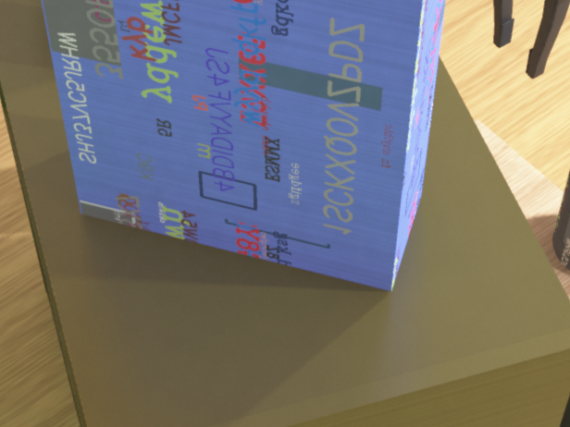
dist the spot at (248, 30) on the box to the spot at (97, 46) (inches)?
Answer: 2.9in.
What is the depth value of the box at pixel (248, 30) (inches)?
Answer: 21.6in.
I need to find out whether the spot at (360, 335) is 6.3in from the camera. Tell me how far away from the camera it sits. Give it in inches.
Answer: 25.4in.
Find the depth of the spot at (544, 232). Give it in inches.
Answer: 51.2in.
